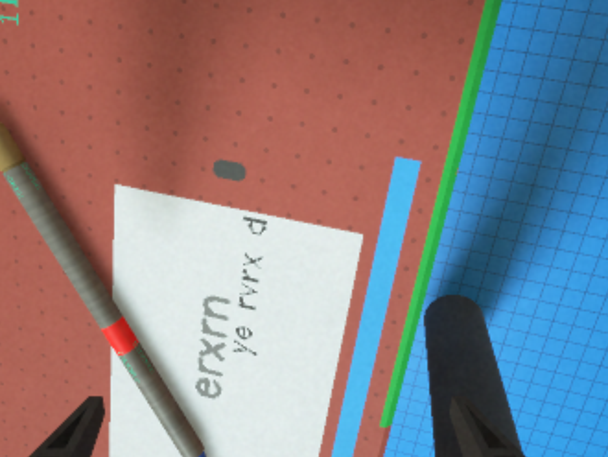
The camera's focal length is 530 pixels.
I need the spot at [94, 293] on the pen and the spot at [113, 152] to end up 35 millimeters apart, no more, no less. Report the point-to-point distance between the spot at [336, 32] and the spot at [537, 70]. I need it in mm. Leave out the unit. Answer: 655
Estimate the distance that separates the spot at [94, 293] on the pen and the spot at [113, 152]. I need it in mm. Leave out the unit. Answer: 42
